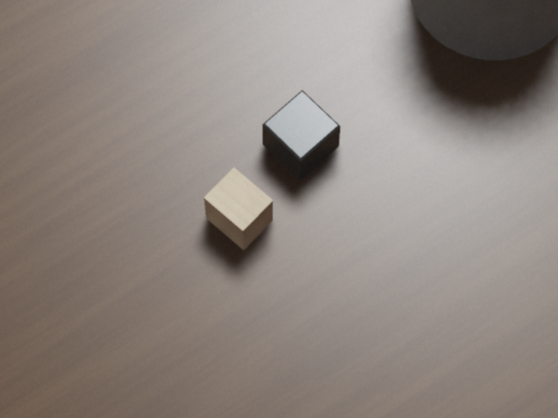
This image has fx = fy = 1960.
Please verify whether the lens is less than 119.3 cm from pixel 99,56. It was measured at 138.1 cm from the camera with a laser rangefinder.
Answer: No.
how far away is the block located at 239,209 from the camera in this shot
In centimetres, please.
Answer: Approximately 129.9 cm.
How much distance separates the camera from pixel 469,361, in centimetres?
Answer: Approximately 129.9 cm.
